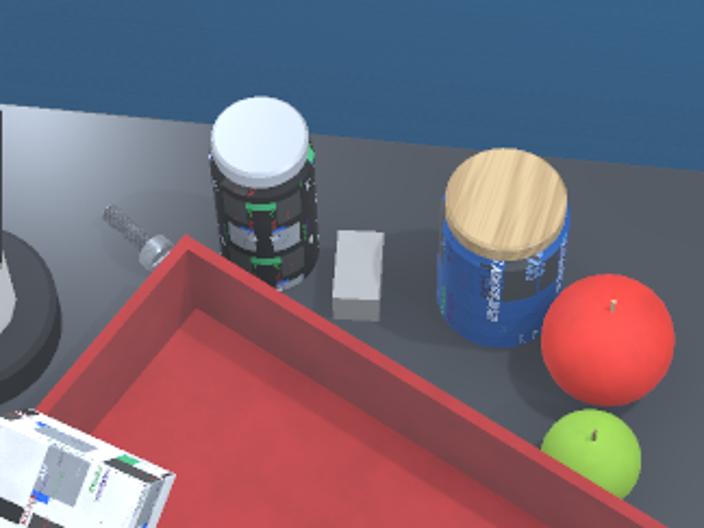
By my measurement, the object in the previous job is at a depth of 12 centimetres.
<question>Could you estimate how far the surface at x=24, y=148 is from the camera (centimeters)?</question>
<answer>About 157 centimetres.</answer>
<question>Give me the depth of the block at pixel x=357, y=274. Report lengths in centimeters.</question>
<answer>Estimated at 148 centimetres.</answer>
